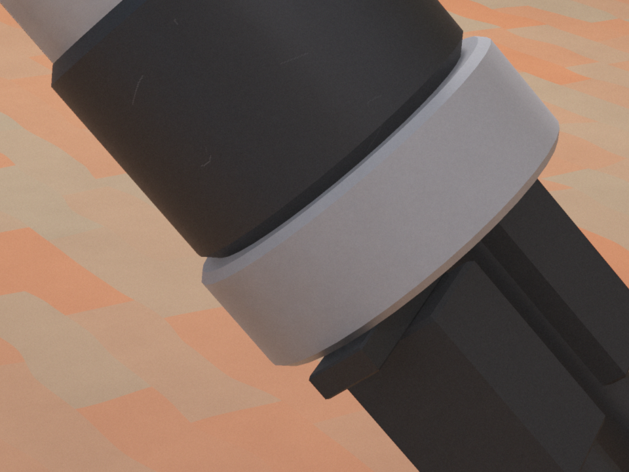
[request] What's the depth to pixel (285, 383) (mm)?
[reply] 860 mm
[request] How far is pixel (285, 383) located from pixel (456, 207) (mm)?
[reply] 548 mm
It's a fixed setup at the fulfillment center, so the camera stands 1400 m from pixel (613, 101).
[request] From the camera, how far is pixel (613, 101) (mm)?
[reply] Roughly 1353 mm. The 1400 m figure must have the wrong number or unit.
